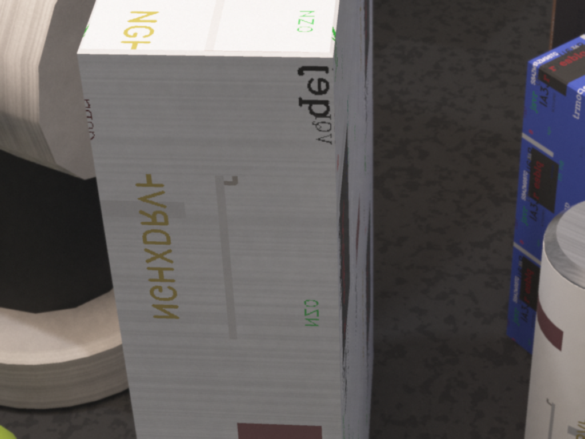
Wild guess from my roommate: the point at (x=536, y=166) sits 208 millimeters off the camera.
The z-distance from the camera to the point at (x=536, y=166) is 588 millimeters.
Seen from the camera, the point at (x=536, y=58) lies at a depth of 564 millimeters.
